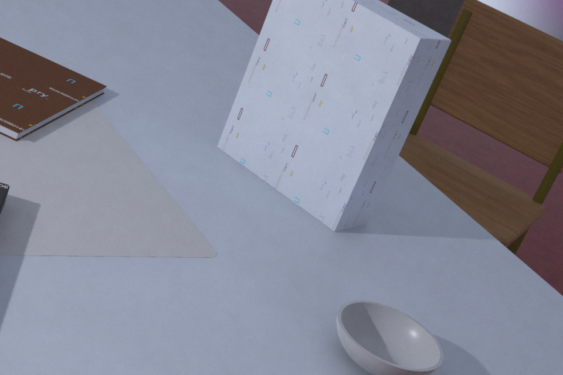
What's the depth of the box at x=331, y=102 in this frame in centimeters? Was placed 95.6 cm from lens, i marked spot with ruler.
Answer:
95.6 centimeters
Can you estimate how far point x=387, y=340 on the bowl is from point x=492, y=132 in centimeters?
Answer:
182.2 centimeters
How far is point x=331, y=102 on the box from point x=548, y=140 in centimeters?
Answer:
164.8 centimeters
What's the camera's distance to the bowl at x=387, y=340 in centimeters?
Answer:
80.2 centimeters
